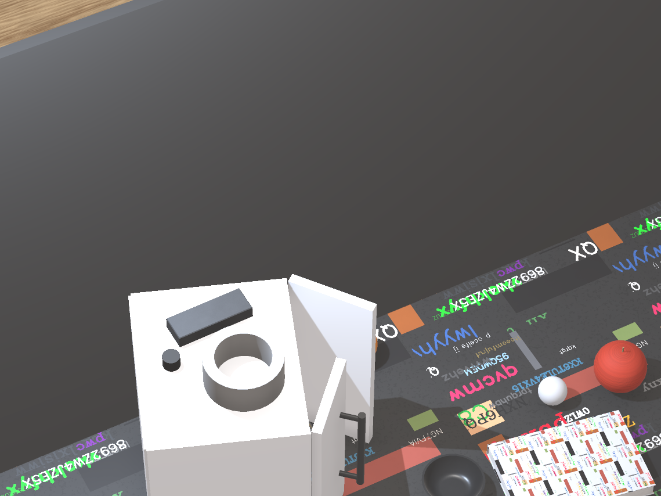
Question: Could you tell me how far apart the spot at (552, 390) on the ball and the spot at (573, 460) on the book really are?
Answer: 0.12 metres

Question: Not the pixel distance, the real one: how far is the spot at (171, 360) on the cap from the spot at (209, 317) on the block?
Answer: 0.09 metres

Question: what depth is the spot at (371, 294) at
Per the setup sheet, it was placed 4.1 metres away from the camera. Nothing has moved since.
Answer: 4.1 metres

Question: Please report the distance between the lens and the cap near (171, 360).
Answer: 3.12 metres

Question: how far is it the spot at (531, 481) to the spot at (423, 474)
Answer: 0.15 metres

